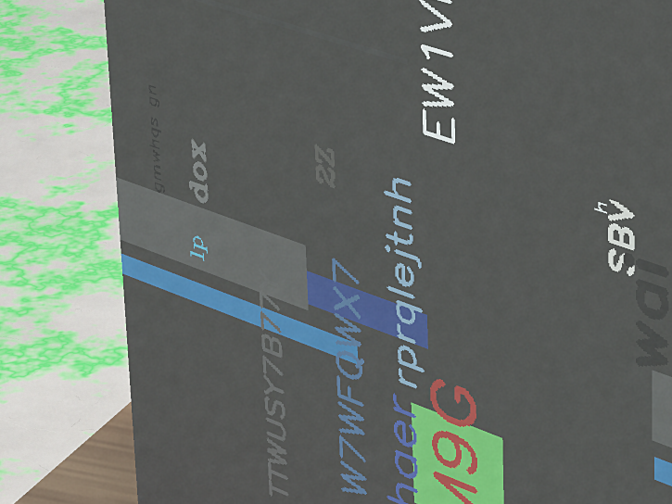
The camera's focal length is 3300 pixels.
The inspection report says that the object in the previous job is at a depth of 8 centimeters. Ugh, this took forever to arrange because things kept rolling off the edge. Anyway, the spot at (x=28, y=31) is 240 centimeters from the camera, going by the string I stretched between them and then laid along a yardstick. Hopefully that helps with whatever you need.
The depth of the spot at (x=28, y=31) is 240 centimeters.
